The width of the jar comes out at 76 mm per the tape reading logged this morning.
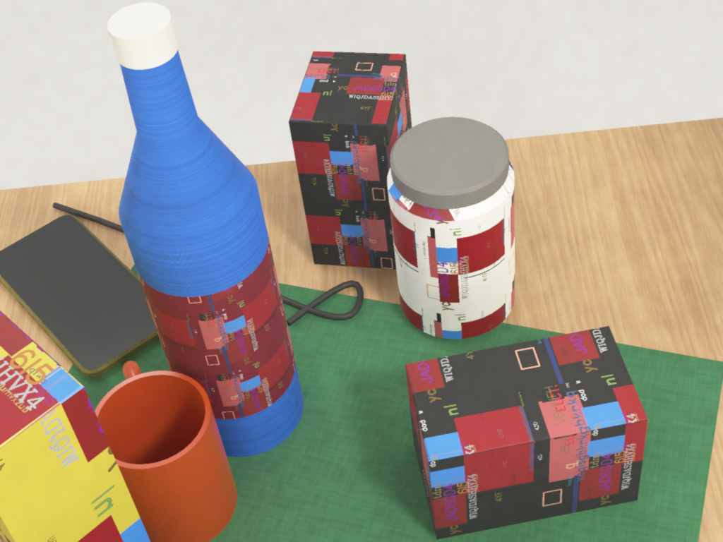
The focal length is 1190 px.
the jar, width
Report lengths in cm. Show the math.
Actual span = 7.6 cm (from the question)
There's nothing to calculate: the width is 7.6 cm.
